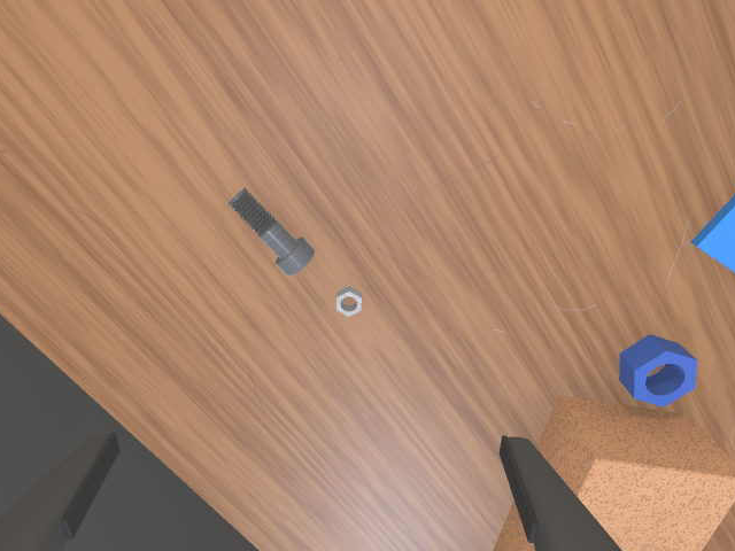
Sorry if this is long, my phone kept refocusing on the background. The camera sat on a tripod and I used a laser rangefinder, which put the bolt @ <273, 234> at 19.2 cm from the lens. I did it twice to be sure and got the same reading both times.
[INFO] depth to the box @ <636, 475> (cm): 20.9
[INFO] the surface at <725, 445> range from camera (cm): 25.8
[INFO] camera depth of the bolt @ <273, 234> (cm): 19.2
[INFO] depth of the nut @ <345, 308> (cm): 21.6
